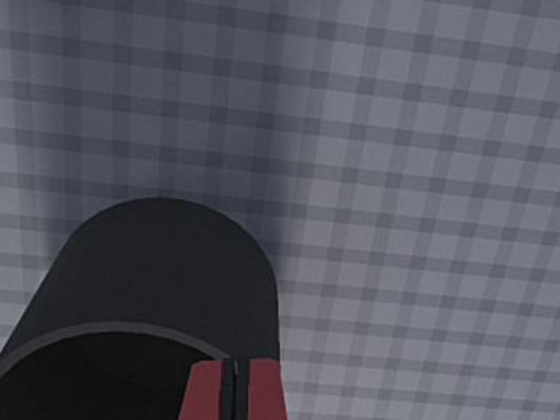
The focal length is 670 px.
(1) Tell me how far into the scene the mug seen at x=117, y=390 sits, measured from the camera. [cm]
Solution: 26.4 cm
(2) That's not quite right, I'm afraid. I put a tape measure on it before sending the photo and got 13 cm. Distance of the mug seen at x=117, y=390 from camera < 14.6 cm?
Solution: yes
